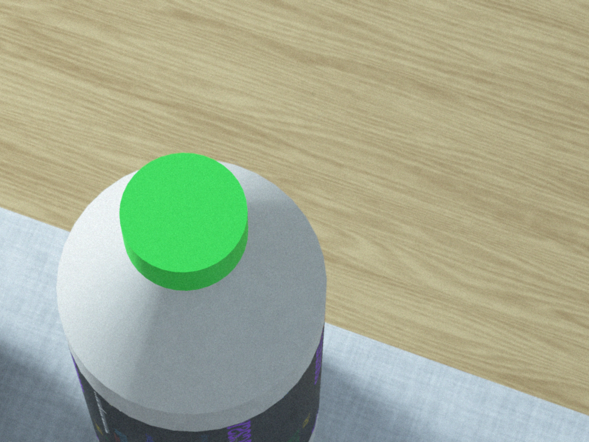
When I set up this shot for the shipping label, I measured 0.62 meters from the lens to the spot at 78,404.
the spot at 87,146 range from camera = 1.52 meters
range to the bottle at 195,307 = 0.48 meters
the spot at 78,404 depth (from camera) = 0.62 meters
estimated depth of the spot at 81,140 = 1.53 meters
